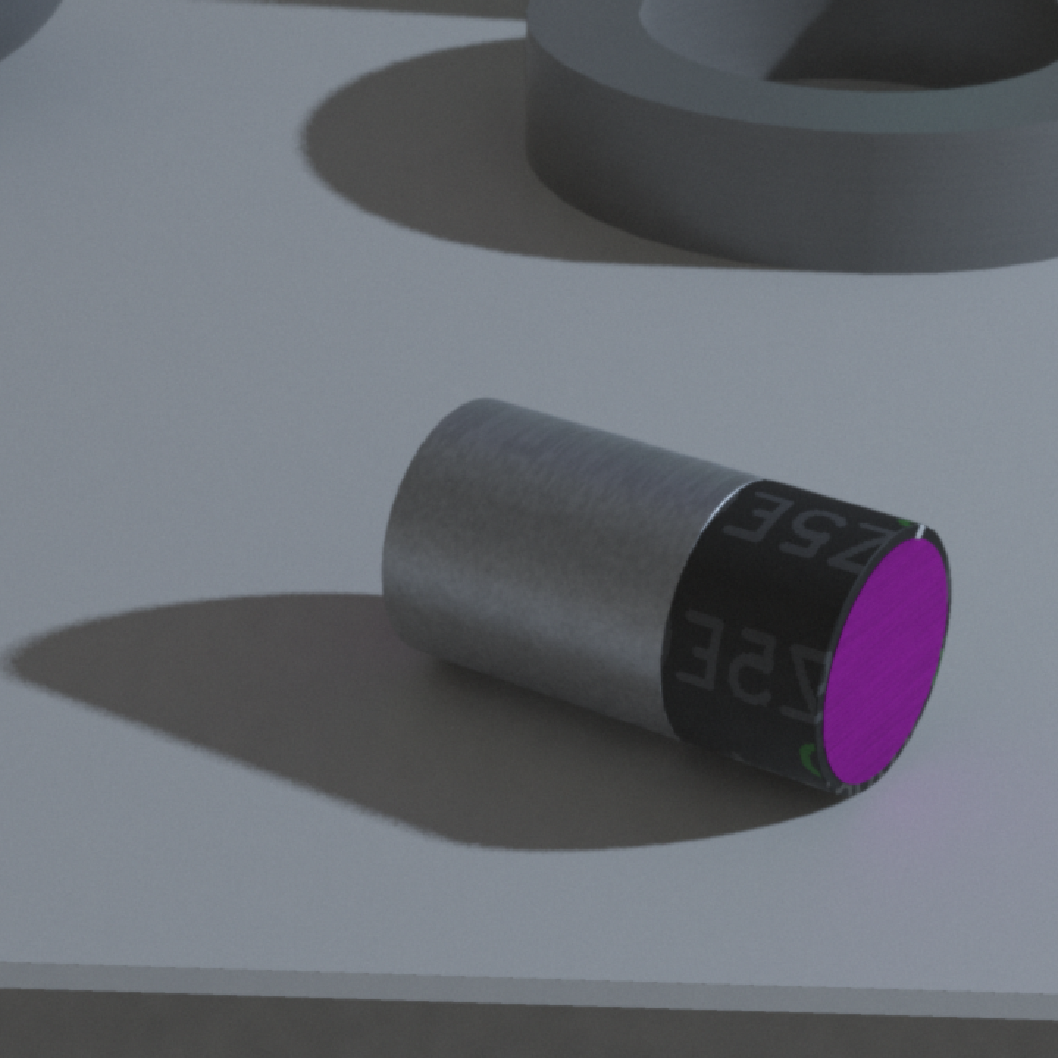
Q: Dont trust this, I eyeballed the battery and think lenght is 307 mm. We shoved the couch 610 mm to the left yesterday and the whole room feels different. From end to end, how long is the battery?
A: 68 mm.
